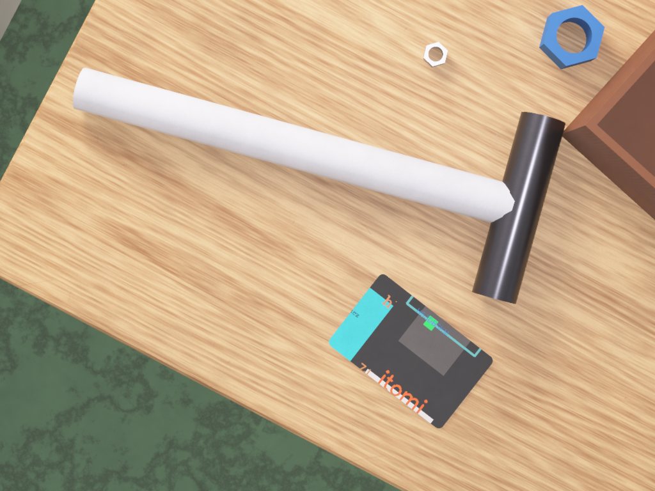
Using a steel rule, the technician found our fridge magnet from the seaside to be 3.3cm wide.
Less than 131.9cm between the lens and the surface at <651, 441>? yes
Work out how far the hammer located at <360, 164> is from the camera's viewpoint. Roughly 74.9cm.
